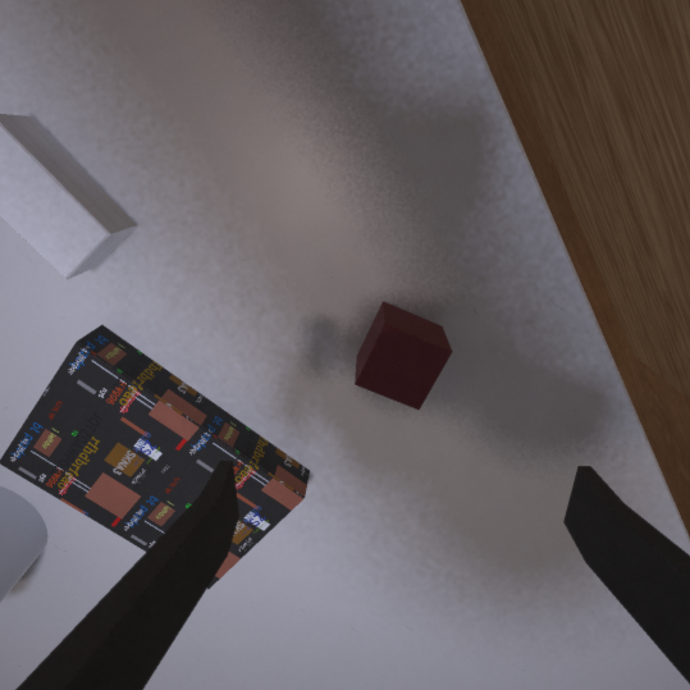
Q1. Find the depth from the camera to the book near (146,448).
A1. 29.8 cm

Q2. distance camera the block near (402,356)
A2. 25.1 cm

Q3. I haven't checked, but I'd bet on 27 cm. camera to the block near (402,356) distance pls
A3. 25.1 cm

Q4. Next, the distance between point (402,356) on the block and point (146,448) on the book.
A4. 17.6 cm

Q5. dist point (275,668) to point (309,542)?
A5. 15.8 cm

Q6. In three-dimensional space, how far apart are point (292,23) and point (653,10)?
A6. 40.8 cm

